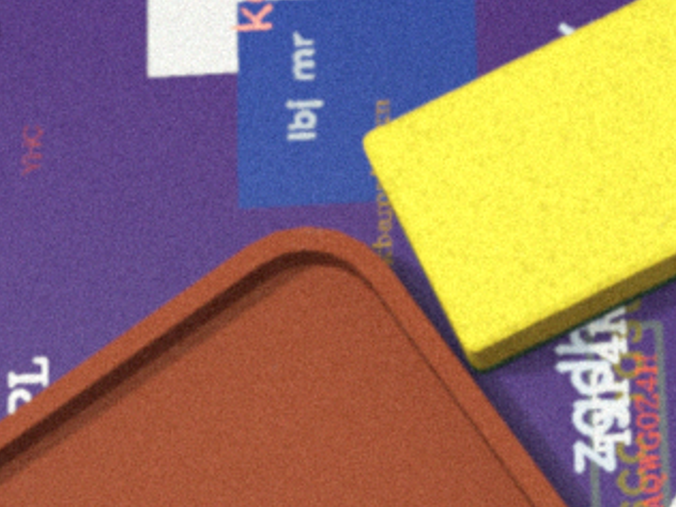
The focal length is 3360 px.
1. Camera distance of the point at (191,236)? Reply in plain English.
The depth is 99.9cm.
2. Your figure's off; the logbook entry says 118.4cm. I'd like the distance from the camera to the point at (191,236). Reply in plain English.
The camera is 118.4cm from the point at (191,236).
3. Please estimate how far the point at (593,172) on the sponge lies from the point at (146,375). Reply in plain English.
17.2cm
